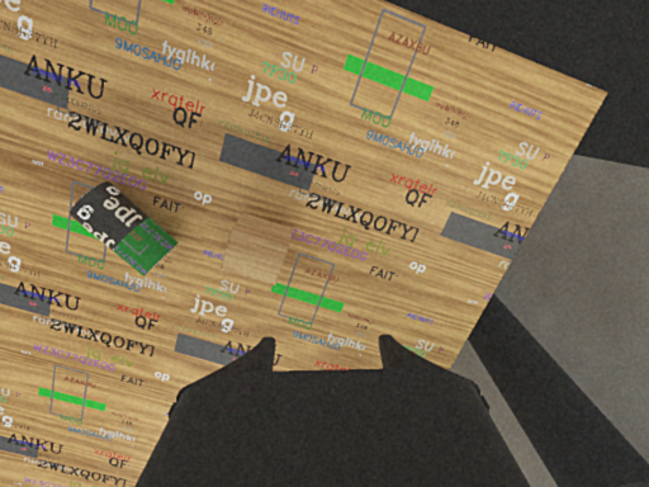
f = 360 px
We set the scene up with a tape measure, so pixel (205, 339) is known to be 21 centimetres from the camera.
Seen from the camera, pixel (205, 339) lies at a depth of 21 centimetres.
